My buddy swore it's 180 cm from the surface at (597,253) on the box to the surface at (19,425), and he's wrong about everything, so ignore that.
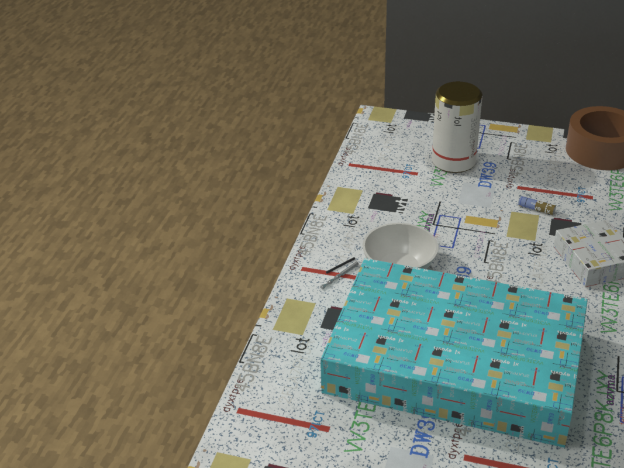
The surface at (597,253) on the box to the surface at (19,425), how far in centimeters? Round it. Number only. 155
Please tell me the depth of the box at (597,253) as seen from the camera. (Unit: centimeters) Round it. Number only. 120
